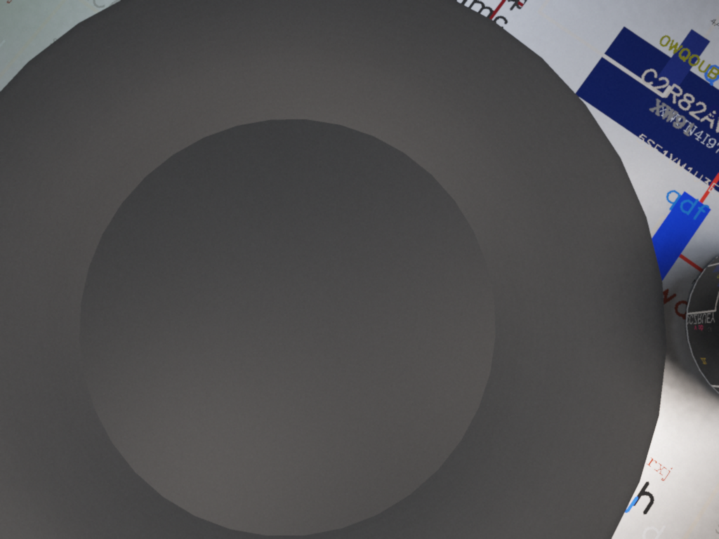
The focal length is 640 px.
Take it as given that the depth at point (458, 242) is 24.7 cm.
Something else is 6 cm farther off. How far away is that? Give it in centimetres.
It works out to 30.7 cm.
